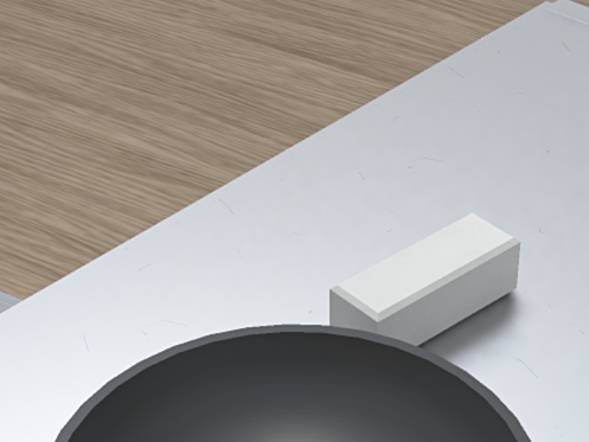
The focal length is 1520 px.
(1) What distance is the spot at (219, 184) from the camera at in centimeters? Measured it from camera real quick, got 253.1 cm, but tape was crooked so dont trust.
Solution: Approximately 244.8 cm
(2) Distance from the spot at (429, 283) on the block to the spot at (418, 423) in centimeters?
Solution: Approximately 5 cm
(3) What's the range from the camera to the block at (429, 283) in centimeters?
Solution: Approximately 40.3 cm
